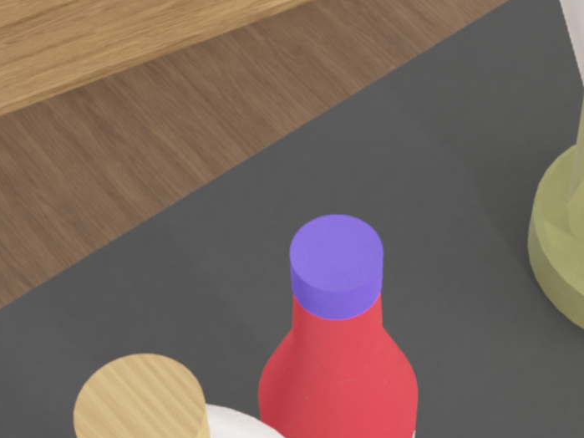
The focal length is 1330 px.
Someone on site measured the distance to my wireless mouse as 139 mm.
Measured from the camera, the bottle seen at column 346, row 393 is 467 mm away.
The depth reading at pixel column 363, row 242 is 430 mm.
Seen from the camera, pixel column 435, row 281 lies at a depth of 696 mm.
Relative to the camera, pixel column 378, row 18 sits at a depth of 1876 mm.
